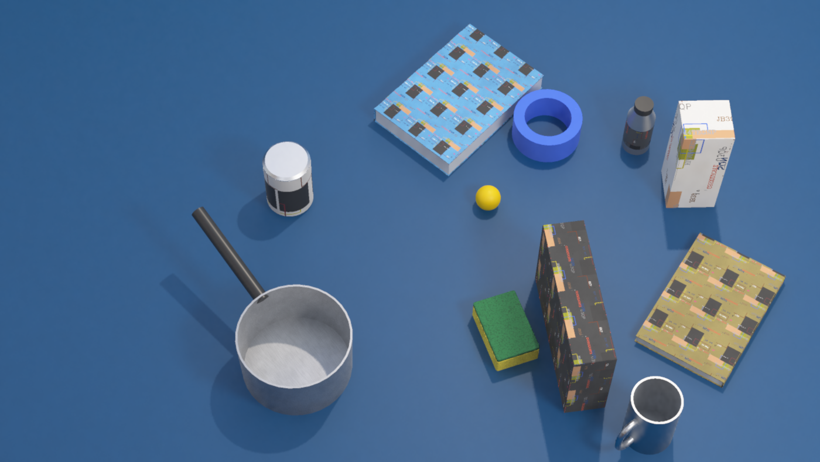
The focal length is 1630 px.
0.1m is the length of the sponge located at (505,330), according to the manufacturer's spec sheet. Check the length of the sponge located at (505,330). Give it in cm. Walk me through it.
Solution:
True size ≈ 10.0 cm (your figure)
Answer: 10.0 cm
